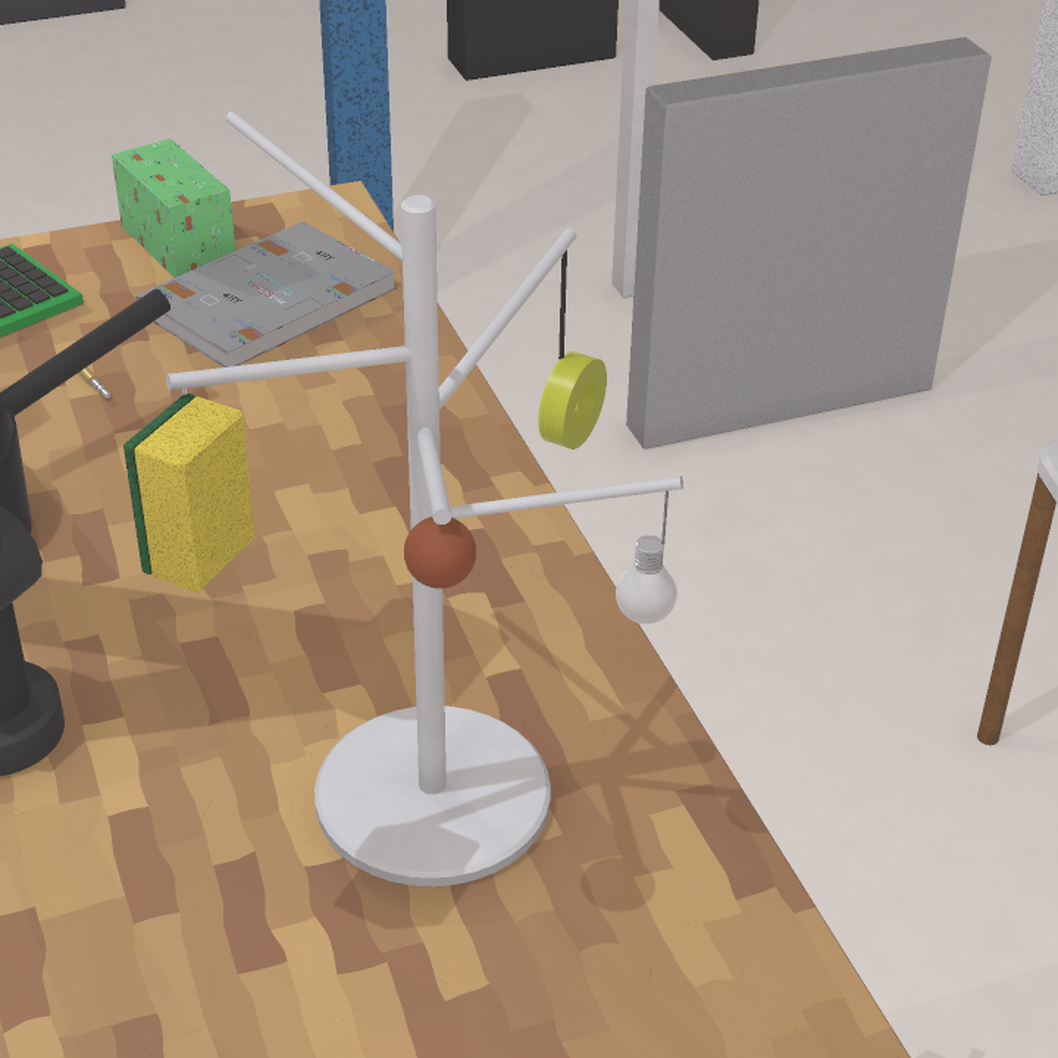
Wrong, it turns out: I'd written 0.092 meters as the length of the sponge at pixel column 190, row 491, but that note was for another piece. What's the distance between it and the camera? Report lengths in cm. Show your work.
Physical size ~ 10.1 cm
Opposite edges: (180, 399), (199, 589)
Apparent size = sqrt((199 - 180)**2 + (589 - 399)**2) = 191 px
Focal length ~ 1840 px
Distance = focal length * physical size / apparent size = 1840 * 10.1 / 191 = 97.3 cm
